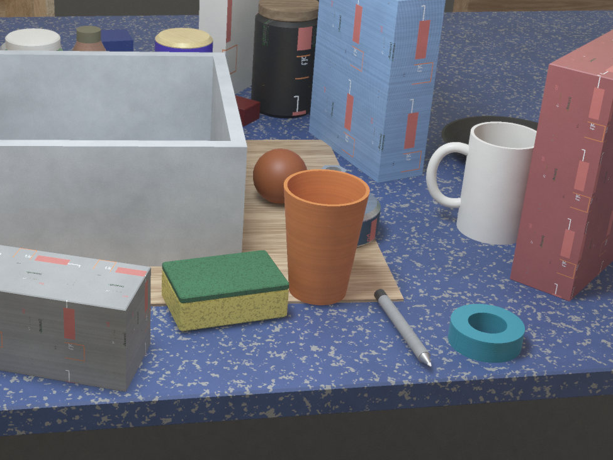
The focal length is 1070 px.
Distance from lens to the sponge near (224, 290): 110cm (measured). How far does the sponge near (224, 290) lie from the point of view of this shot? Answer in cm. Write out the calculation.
Distance from the camera = 110.0 cm (as stated)
No estimate is needed, so the answer is 110.0 cm.
